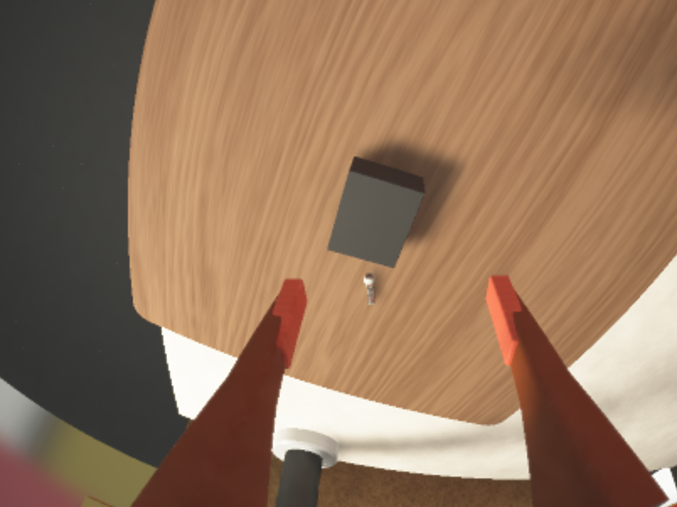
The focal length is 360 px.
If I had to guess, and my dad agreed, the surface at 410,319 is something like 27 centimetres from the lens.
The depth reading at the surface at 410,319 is 27.4 centimetres.
